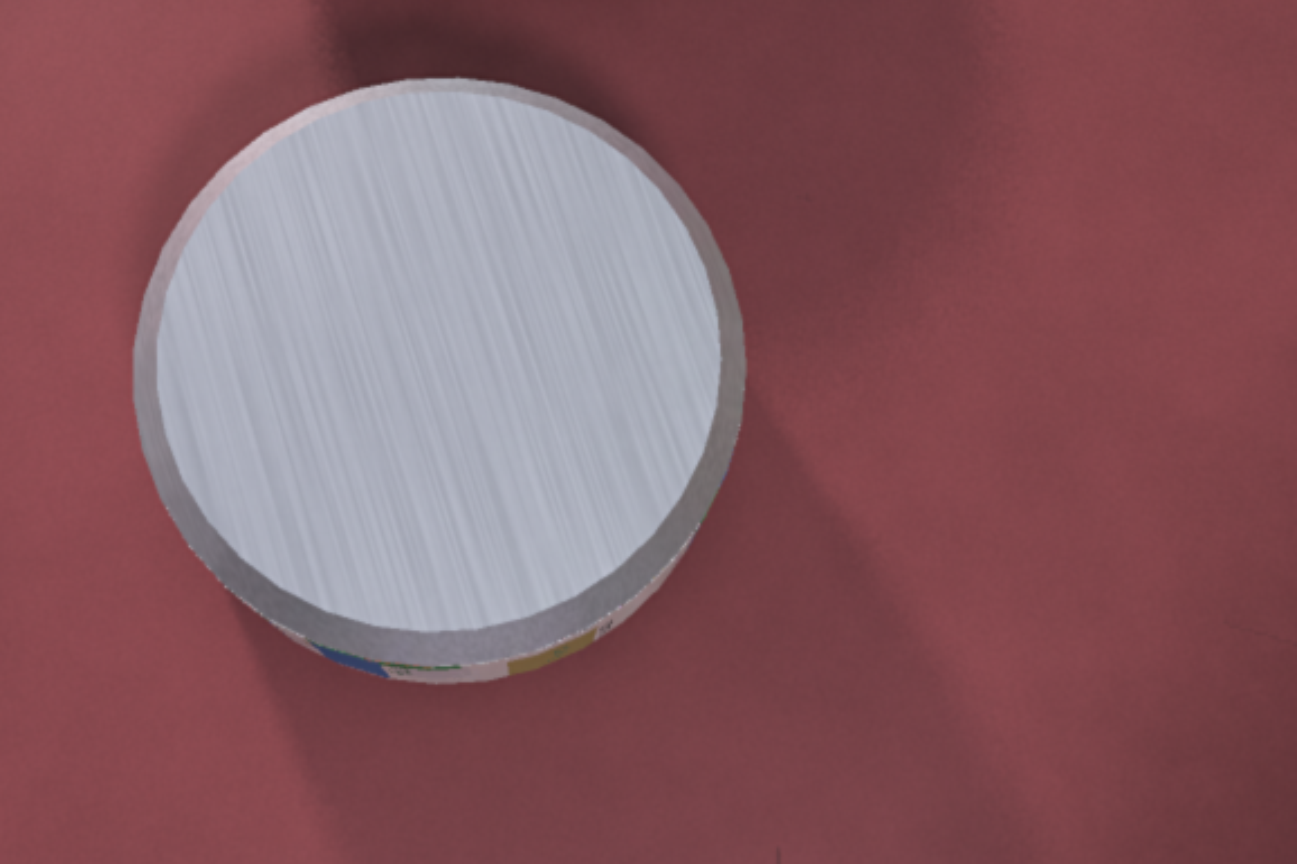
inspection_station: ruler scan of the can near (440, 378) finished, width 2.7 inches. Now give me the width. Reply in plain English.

2.7 inches wide.

